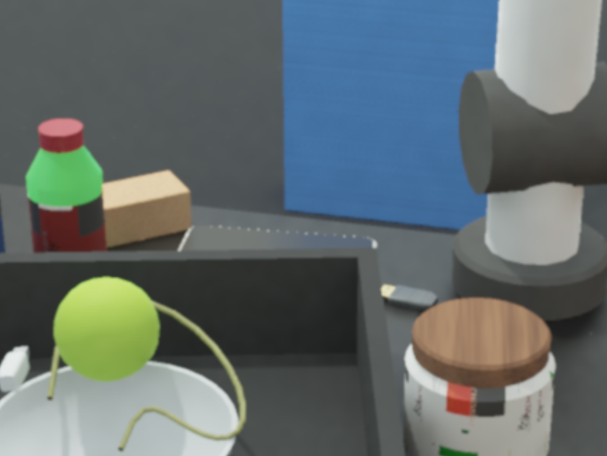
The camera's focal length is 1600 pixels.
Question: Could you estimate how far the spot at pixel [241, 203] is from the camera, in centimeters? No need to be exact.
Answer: 265 cm

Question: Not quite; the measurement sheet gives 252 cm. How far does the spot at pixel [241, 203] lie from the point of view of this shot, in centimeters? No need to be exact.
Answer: 252 cm

